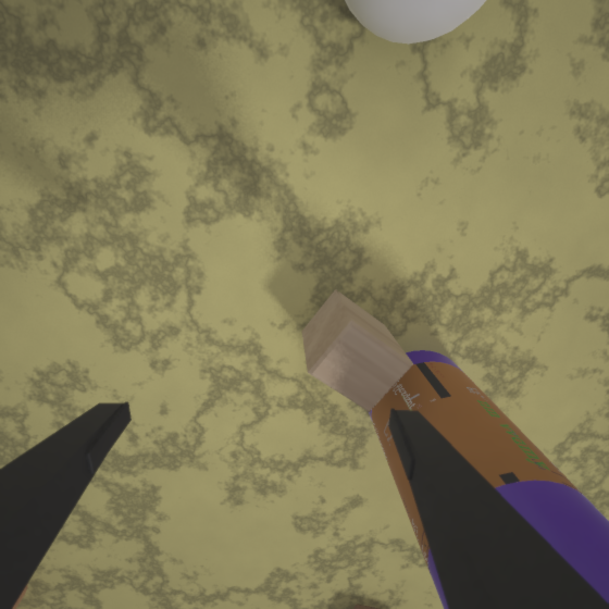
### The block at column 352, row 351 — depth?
The camera is 15.6 cm from the block at column 352, row 351.

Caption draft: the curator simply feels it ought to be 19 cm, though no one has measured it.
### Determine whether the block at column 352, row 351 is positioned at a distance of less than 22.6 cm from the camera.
Yes

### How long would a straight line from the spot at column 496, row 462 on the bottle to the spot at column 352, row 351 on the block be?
Around 6.8 cm.

